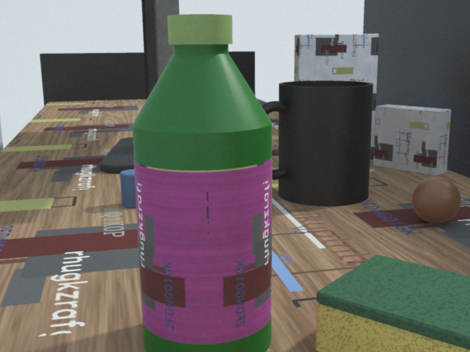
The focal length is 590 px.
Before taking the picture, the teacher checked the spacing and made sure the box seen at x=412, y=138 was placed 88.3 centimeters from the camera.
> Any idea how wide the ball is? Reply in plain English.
The width of the ball is 5 centimeters.
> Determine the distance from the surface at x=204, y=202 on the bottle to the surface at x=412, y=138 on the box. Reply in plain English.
The straight-line distance between the surface at x=204, y=202 on the bottle and the surface at x=412, y=138 on the box is 61.9 centimeters.
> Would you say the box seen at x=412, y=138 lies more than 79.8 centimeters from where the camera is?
Yes.
